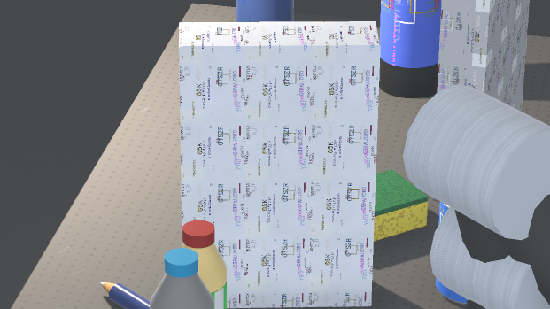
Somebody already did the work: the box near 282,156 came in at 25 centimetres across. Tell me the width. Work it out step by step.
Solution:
True size = 25.0 cm (your figure)
No estimate is needed, so the answer is 25.0 cm.
